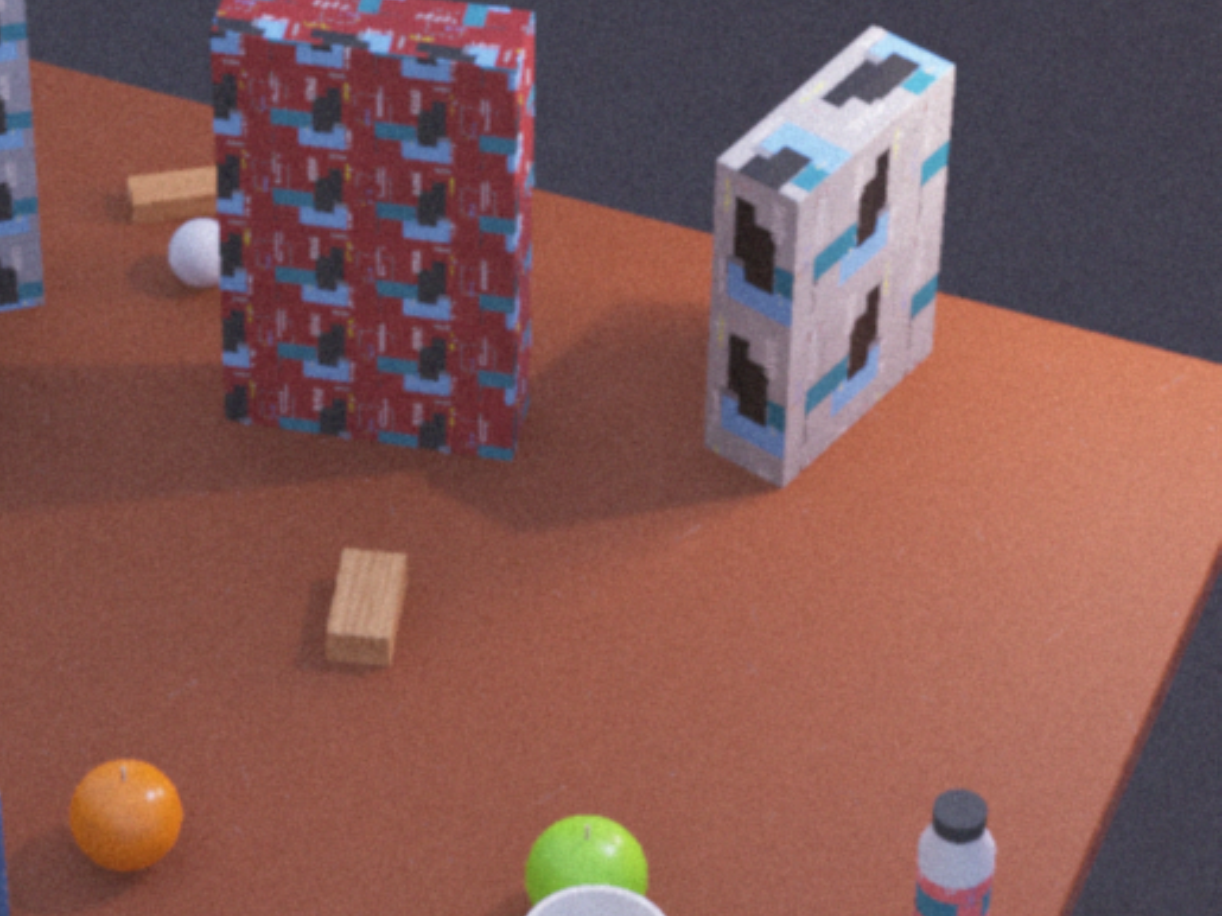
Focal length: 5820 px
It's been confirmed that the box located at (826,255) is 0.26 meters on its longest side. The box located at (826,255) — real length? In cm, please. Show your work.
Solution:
Real size = 26.0 cm, as given
No estimate is needed, so the answer is 26.0 cm.
